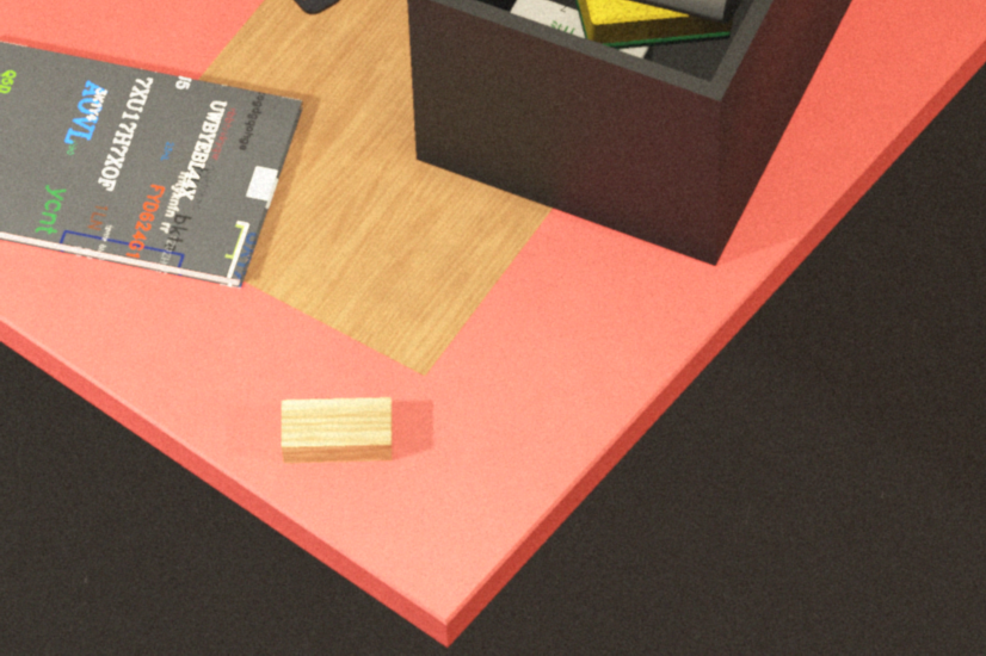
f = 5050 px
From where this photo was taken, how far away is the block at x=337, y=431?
2.97 metres.
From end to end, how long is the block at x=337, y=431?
0.06 metres.
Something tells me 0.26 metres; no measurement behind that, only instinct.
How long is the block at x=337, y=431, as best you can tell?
0.06 metres.
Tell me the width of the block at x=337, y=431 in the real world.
0.04 metres.
